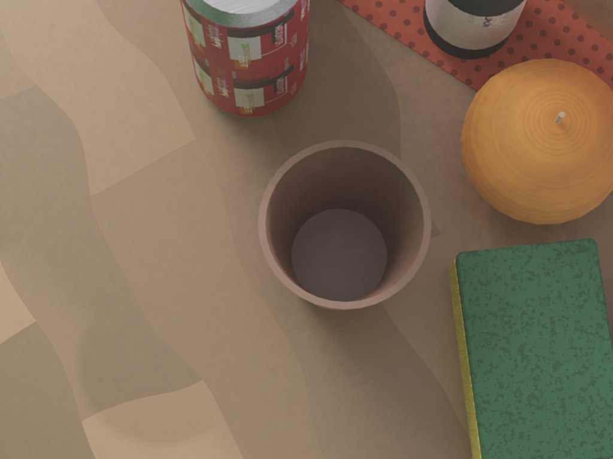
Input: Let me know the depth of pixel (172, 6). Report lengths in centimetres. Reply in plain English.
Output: Pixel (172, 6) sits 70.7 centimetres from the camera.
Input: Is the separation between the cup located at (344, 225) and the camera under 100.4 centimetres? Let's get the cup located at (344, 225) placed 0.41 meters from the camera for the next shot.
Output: Yes
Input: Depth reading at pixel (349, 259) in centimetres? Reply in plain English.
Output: Seen from the camera, pixel (349, 259) lies at a depth of 67.9 centimetres.
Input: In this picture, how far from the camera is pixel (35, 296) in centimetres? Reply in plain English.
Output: Relative to the camera, pixel (35, 296) sits at a depth of 67.8 centimetres.
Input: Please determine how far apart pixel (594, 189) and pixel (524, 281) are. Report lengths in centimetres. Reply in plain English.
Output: The distance from pixel (594, 189) to pixel (524, 281) is 5 centimetres.
